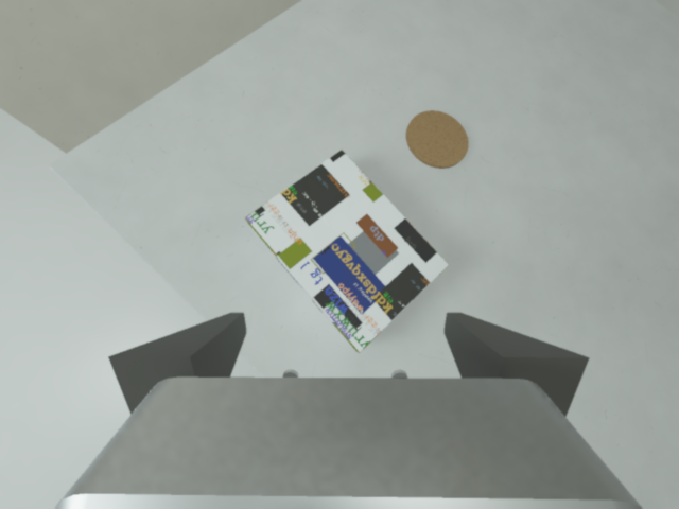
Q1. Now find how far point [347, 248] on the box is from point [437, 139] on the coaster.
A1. 8.2 inches

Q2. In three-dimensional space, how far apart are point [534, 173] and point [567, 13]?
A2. 13.2 inches

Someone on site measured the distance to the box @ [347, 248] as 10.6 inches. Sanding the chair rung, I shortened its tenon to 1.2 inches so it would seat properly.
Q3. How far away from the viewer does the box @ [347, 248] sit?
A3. 10.6 inches

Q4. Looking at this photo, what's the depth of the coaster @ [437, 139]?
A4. 13.9 inches

